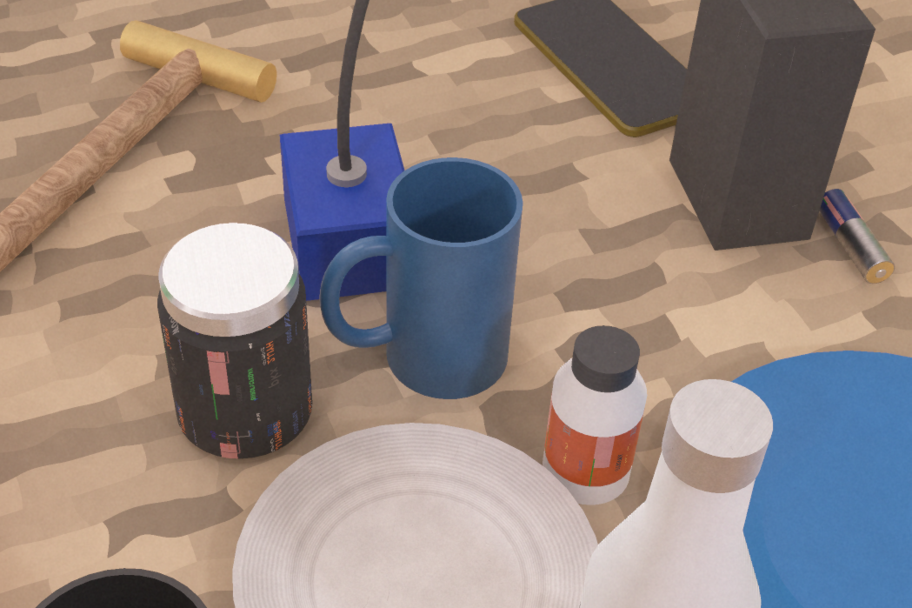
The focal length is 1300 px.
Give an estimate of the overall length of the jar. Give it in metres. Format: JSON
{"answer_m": 0.12}
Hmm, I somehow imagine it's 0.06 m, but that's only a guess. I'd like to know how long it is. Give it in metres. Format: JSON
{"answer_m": 0.12}
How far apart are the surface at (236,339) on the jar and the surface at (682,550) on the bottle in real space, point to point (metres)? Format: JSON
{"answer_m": 0.26}
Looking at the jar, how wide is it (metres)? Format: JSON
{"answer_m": 0.07}
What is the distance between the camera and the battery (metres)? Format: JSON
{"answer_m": 0.76}
